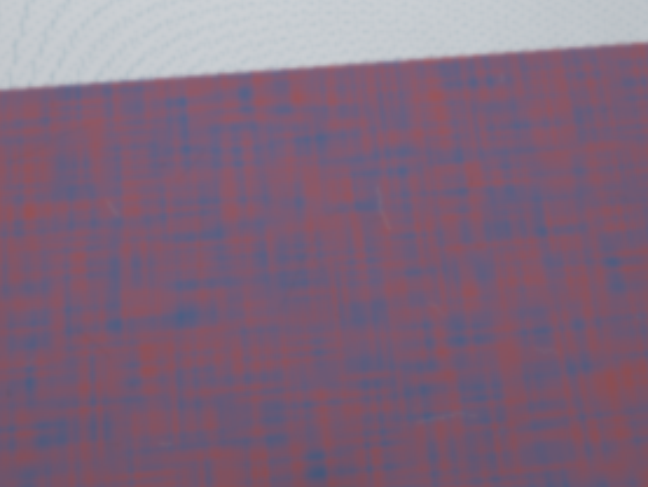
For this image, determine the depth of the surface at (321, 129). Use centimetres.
34.6

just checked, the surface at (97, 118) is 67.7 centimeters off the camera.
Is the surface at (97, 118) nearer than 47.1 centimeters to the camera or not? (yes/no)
no

